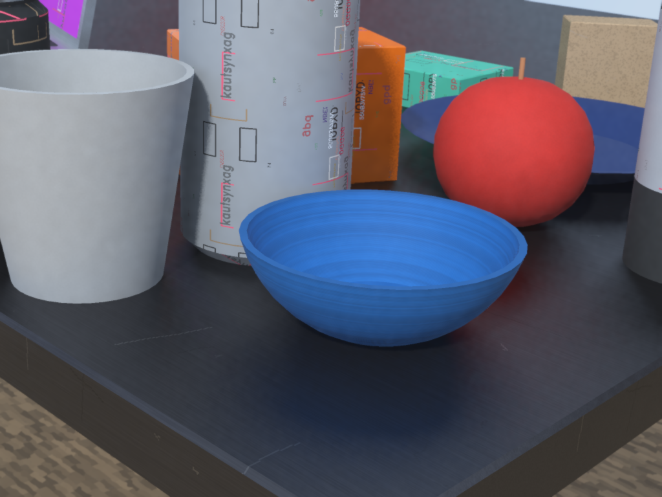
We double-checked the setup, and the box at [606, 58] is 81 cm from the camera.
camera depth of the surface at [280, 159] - 47.5 cm
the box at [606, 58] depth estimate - 81 cm
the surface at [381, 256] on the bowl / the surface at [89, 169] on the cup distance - 14.2 cm
